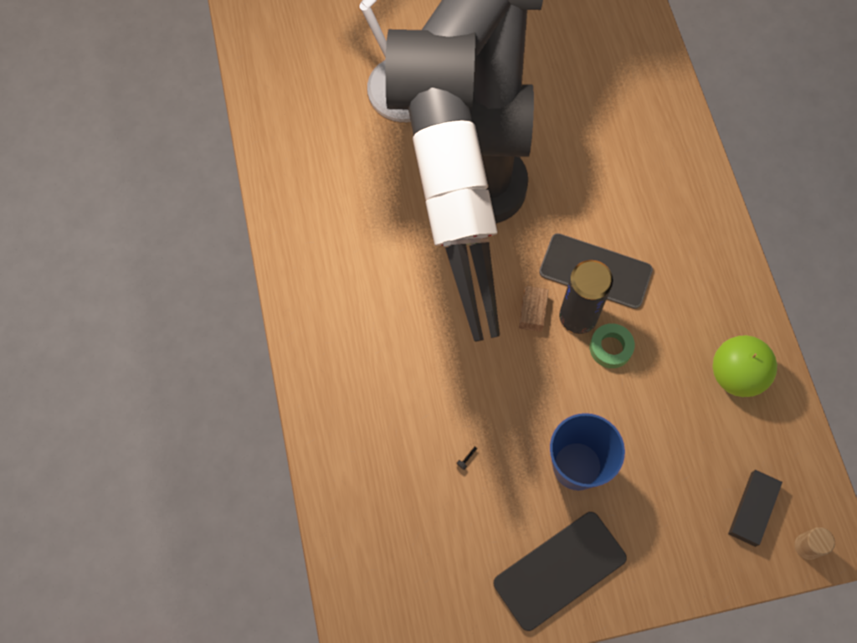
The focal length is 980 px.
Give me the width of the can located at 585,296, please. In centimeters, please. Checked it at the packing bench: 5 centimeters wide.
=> 5 centimeters
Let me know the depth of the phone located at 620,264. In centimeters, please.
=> 135 centimeters
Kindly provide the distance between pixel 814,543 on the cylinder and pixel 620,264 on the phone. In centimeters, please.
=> 43.5 centimeters
